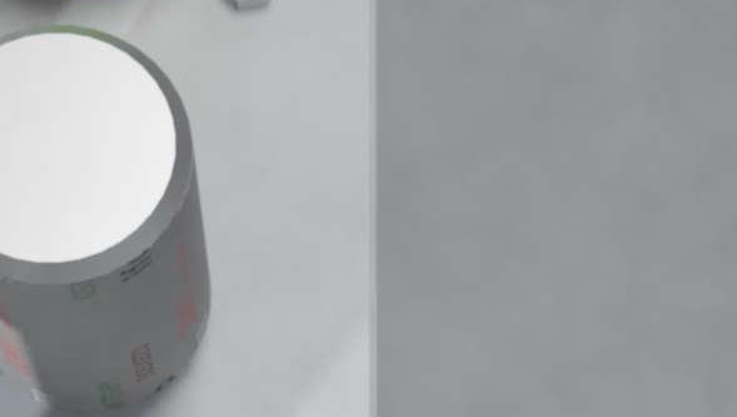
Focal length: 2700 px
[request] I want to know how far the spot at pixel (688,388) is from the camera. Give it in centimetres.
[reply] 171 cm
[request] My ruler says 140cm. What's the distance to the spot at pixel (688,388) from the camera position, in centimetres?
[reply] 140 cm
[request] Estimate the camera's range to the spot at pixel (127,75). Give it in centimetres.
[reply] 52.7 cm
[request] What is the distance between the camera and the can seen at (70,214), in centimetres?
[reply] 51.7 cm
